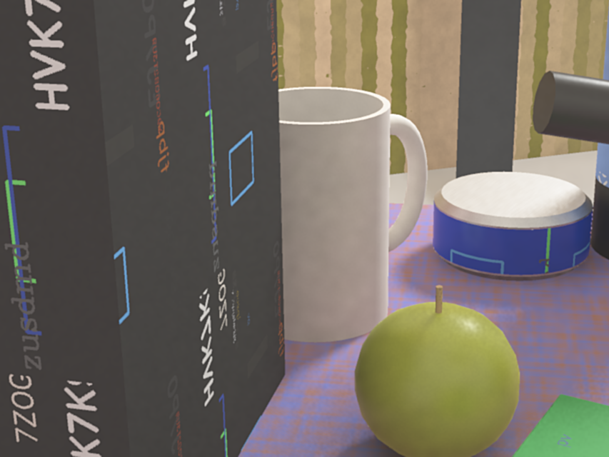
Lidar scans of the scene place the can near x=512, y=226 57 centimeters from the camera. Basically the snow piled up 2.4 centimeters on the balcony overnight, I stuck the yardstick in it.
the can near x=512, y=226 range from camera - 57 centimeters
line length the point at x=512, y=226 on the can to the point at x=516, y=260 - 2 centimeters
